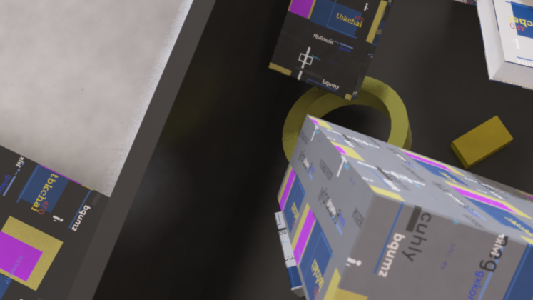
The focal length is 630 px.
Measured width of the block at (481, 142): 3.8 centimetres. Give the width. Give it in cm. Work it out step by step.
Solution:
Actual span = 3.8 cm (given)
There's nothing to calculate: the width is 3.8 cm.
